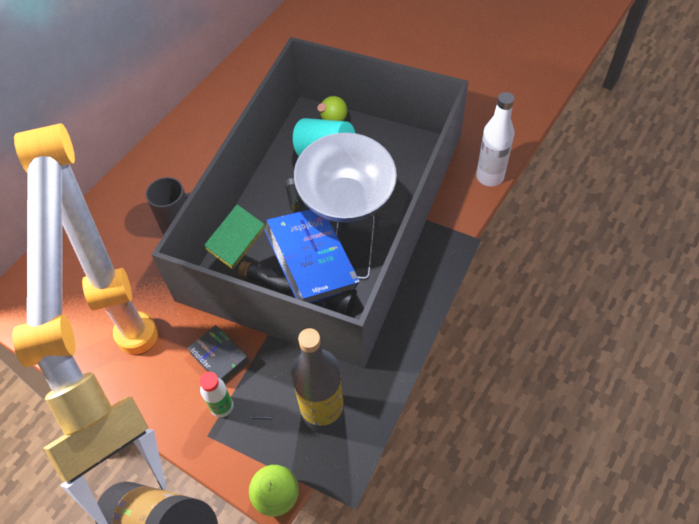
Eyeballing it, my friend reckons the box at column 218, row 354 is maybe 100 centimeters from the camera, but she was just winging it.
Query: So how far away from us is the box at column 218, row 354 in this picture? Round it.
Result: Approximately 132 centimeters.
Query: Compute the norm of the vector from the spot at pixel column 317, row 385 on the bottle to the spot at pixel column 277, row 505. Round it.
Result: Approximately 21 centimeters.
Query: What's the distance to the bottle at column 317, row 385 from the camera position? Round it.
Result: Approximately 109 centimeters.
